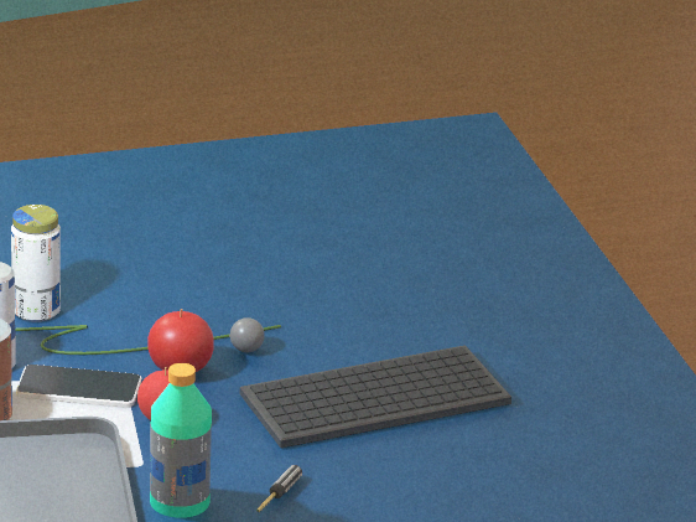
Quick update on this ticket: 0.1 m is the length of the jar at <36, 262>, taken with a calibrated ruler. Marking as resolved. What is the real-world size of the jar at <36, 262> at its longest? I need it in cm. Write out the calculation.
True size ≈ 10.0 cm (given)
So the length is 10.0 cm.
